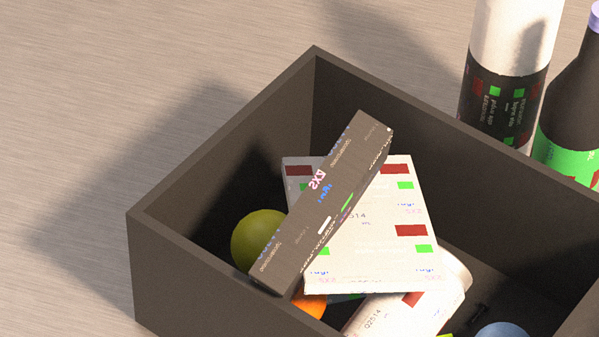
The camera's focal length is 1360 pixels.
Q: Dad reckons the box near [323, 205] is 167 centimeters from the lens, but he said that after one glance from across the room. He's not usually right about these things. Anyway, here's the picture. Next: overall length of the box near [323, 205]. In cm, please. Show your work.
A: Distance ≈ 122.1 cm
Edge pixels: (268, 289), (380, 122)
Span in the image = √((380 − 268)² + (289 − 122)²) = 201 px
Actual span = distance × span in the image / focal length = 122.1 × 201 / 1360 = 18.0 cm
